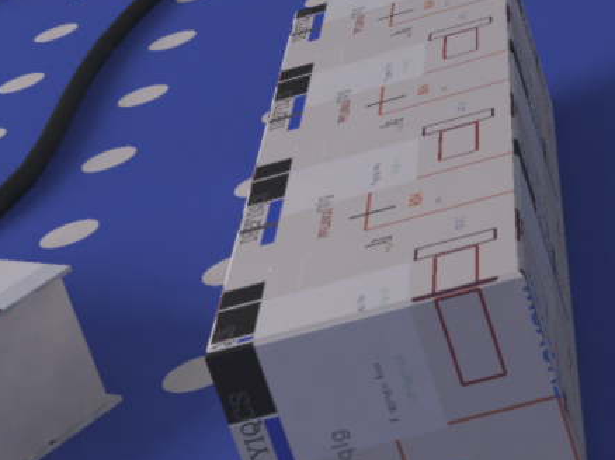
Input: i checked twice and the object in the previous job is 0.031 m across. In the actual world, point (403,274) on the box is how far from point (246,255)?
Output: The distance is about 0.038 m.
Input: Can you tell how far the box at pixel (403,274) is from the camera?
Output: 0.335 m, roughly.
